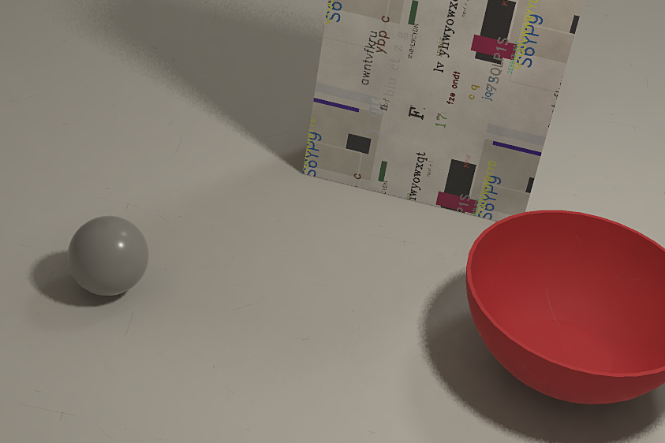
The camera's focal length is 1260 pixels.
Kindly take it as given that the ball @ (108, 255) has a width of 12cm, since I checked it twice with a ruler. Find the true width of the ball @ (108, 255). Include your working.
Actual size: about 12.0 cm (given)
So the width is 12.0 cm.
